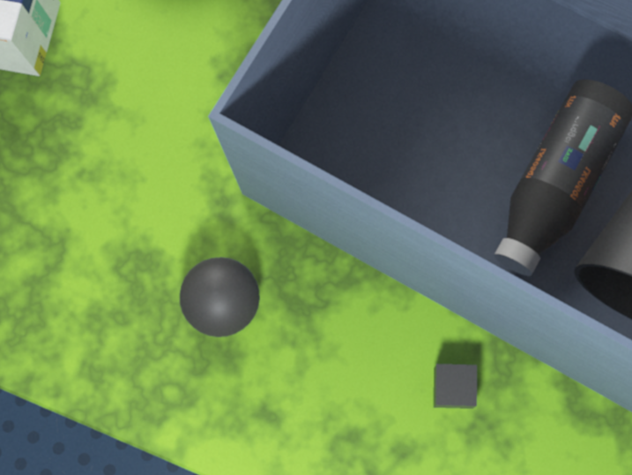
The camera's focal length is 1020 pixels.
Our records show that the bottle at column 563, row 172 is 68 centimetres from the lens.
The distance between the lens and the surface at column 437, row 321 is 71 centimetres.
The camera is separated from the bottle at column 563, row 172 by 68 centimetres.
